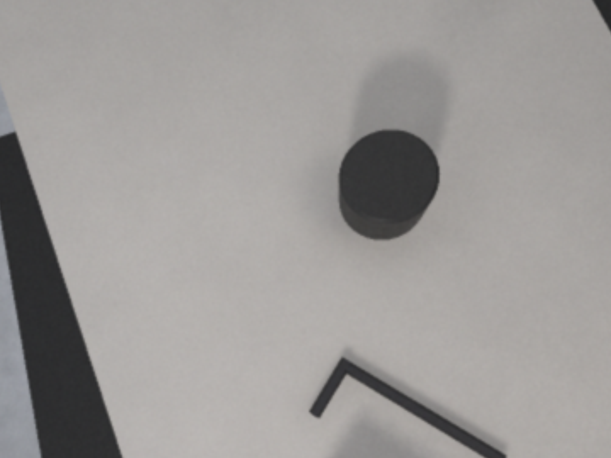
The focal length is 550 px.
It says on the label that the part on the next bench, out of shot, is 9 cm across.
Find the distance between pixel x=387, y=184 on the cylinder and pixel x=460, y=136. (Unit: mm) Approximately 57 millimeters
